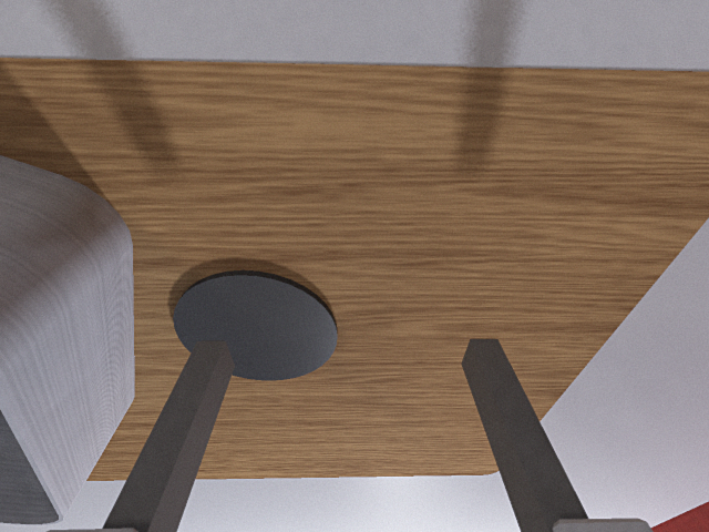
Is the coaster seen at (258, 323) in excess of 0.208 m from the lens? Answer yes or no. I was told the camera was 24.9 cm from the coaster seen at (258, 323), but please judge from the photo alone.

No

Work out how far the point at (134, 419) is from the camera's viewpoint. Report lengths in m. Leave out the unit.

0.235

